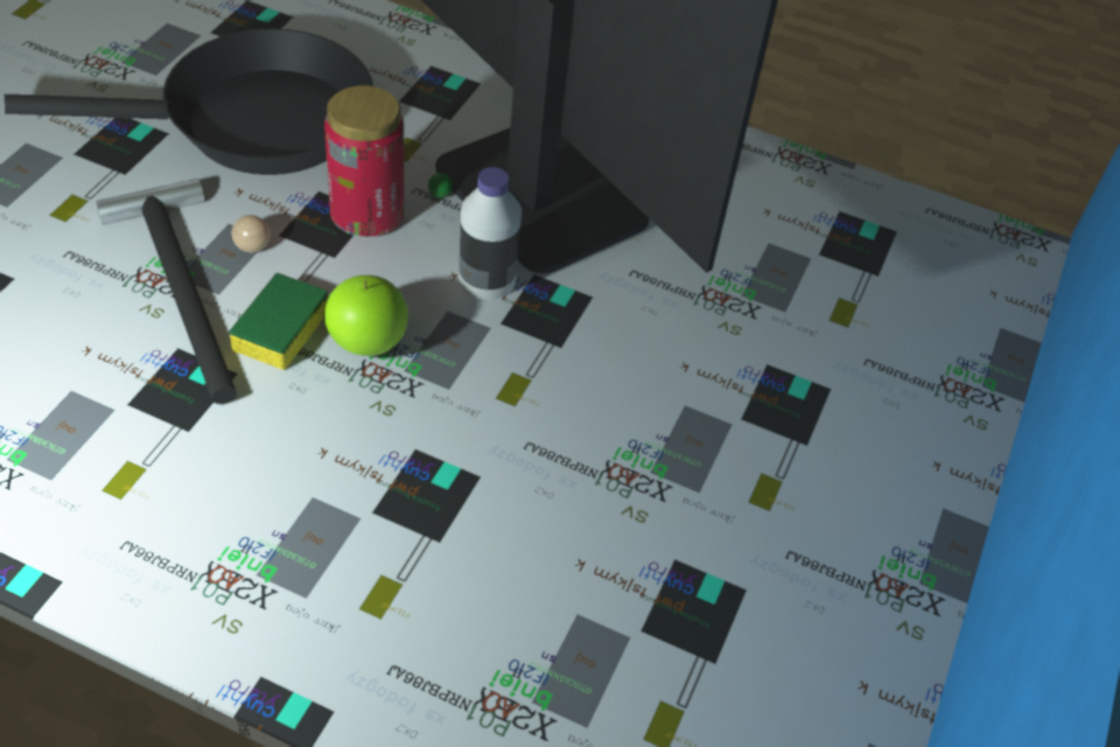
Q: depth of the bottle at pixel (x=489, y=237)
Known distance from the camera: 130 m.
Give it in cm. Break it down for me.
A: 130 m can't be right, so I'll go by the picture.
True span ≈ 5.9 cm
Edges: (460, 232), (518, 234)
Span in the image = √((518 - 460)² + (234 - 232)²) = 58 px
Focal length ≈ 1320 px
Depth = focal length · true span / span in the image = 1320 · 5.9 / 58 = 134.3 cm
